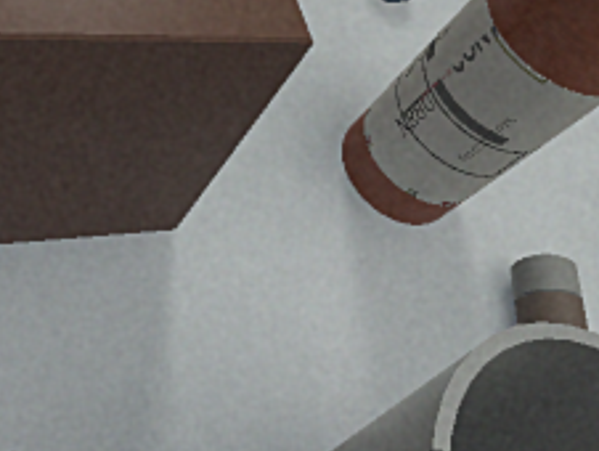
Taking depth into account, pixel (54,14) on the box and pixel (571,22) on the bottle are 4.7 inches apart.
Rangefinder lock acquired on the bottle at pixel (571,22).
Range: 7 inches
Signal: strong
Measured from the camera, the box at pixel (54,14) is 4.6 inches away.
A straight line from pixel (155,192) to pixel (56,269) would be 1.4 inches long.
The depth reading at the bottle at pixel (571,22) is 7 inches.
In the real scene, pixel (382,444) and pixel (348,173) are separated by 4.6 inches, point to point.
